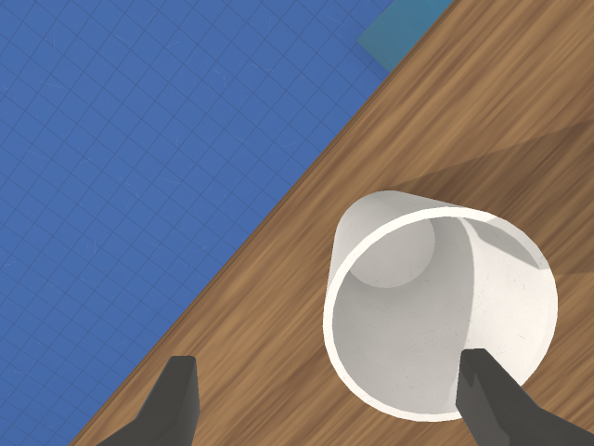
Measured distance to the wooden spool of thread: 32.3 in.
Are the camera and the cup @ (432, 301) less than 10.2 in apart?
yes

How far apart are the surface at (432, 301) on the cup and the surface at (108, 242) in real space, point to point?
42.7 in

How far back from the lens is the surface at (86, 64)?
41.1 in

